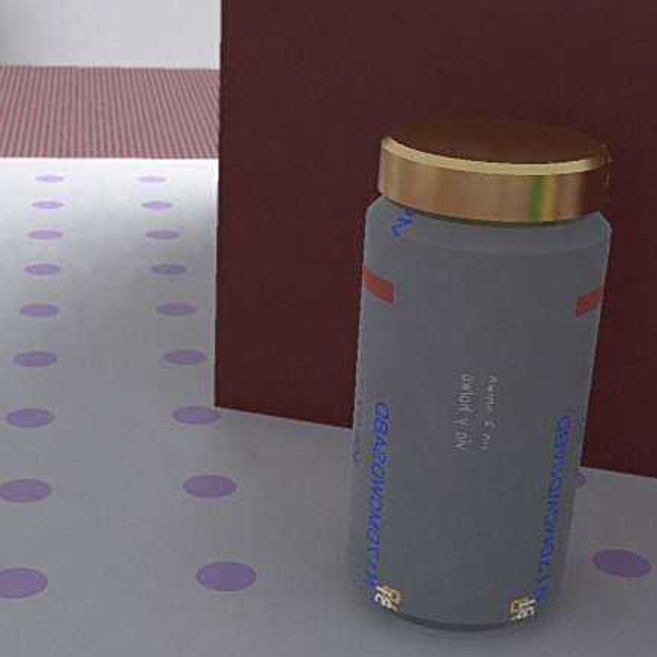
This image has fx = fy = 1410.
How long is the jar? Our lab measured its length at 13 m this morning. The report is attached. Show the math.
13 m can't be right, so I'll go by the picture.
Depth ≈ 36.5 cm
Opposite edges: (463, 631), (495, 120)
Span in the image = √((495 - 463)² + (631 - 120)²) = 512 px
Actual span = depth · span in the image / focal length = 36.5 · 512 / 1410 = 13.3 cm
